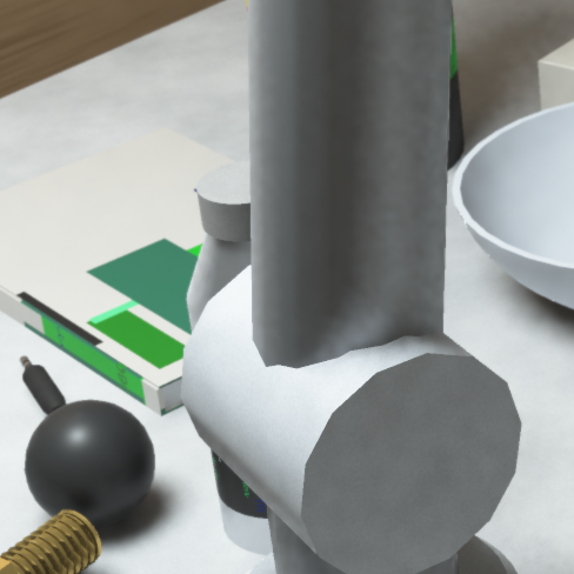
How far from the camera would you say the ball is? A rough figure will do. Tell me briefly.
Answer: Depth: 71 centimetres.
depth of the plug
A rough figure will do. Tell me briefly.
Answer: Roughly 80 centimetres from the viewpoint.
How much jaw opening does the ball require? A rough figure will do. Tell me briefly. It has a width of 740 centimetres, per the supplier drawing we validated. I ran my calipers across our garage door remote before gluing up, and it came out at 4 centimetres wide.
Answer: That 740 centimetres doesn't fit this picture. I'd estimate 4 centimetres.
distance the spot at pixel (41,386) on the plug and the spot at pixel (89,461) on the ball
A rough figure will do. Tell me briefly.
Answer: Estimated: 10 centimetres.
